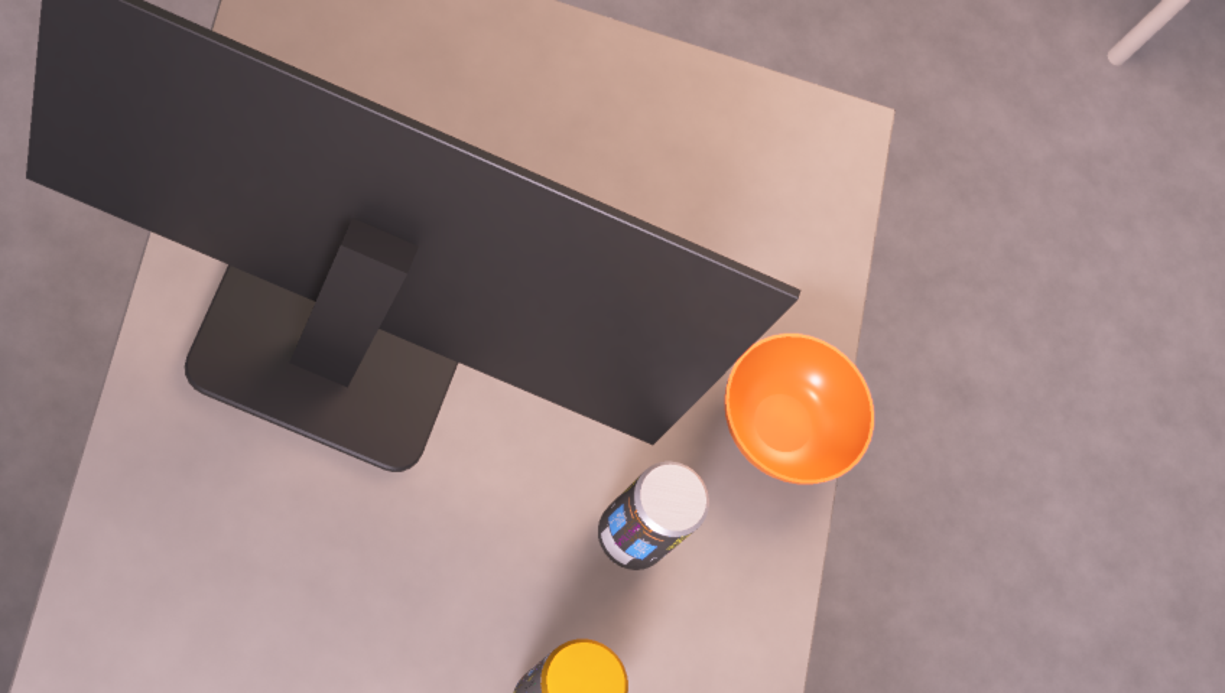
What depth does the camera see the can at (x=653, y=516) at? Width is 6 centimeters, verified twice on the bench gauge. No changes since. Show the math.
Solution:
Physical size = 6.0 cm (as stated)
Edge pixels: (627, 489), (679, 543)
Size in the image = sqrt((679 - 627)^2 + (543 - 489)^2) = 75 px
Focal length ≈ 2190 px
Depth = focal length * physical size / size in the image = 2190 * 6.0 / 75 = 175.2 cm
